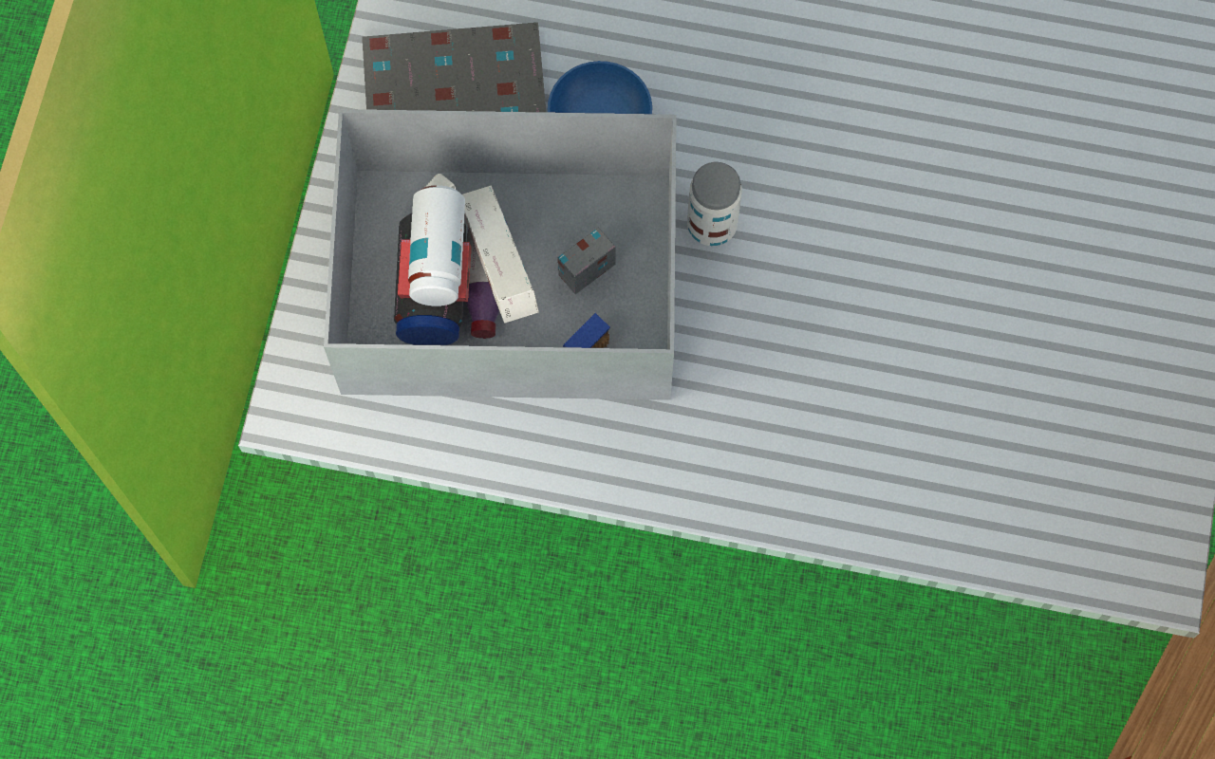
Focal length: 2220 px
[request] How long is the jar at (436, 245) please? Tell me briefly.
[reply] Probably 0.14 m.
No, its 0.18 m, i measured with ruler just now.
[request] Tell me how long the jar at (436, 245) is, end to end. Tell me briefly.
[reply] No need to estimate: it's 0.18 m.
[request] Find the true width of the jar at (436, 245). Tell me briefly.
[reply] 0.08 m
